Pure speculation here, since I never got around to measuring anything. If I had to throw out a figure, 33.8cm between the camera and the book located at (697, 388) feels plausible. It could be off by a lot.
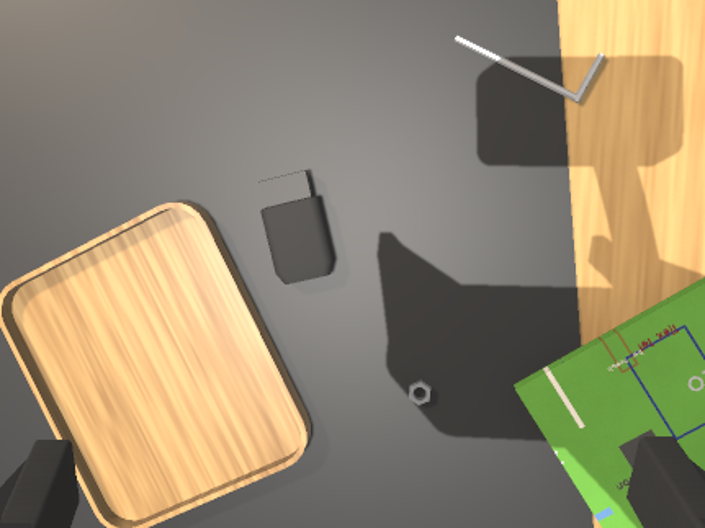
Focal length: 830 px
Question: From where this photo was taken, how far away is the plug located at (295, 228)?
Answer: 38.1cm

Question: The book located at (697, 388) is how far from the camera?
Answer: 37.4cm

